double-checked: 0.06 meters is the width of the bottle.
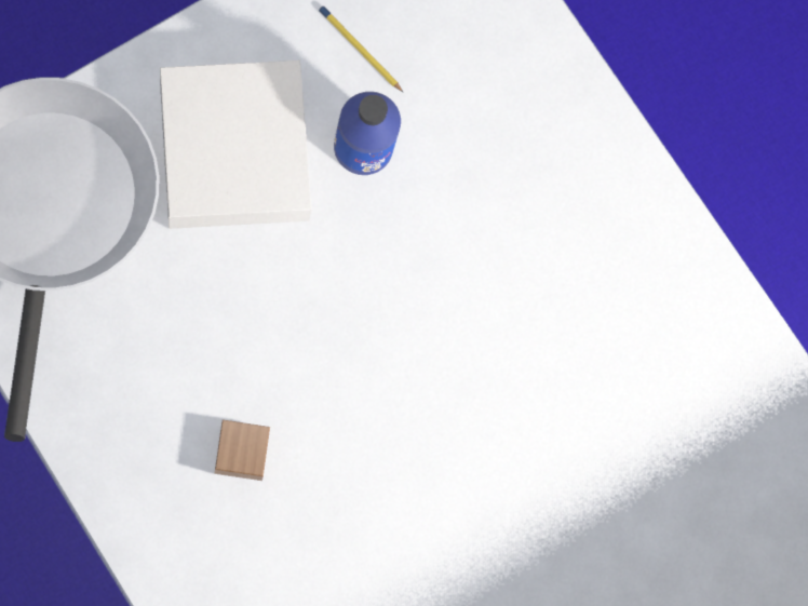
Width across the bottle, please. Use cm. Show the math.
Actual size ~ 6.0 cm (your figure)
Answer: 6.0 cm
